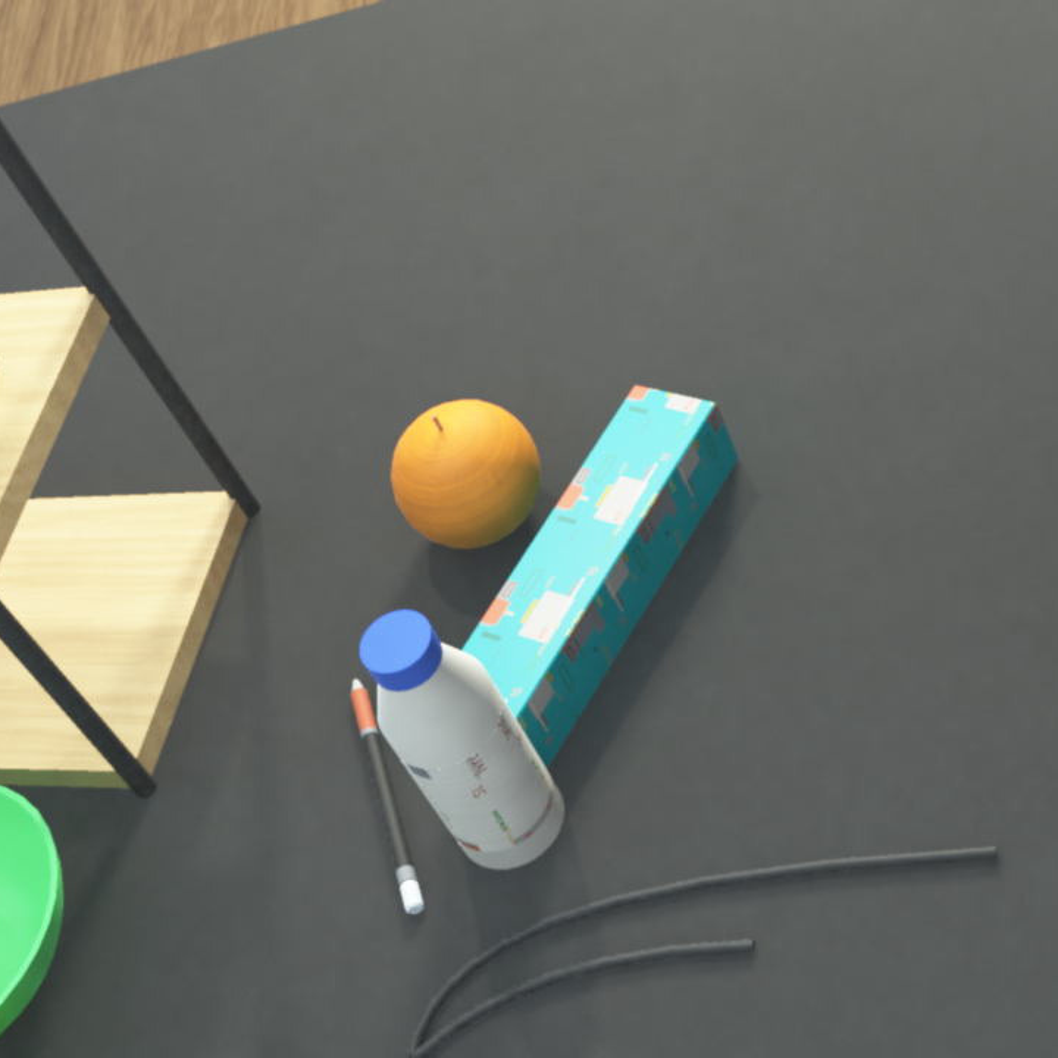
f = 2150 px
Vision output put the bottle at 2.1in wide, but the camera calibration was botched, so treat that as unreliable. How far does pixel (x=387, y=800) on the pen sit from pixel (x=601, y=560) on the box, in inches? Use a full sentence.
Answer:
As the crow flies, pixel (x=601, y=560) on the box to pixel (x=387, y=800) on the pen is 5.6in.
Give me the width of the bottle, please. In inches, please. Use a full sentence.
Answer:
Edge to edge, the bottle spans 1.8in.
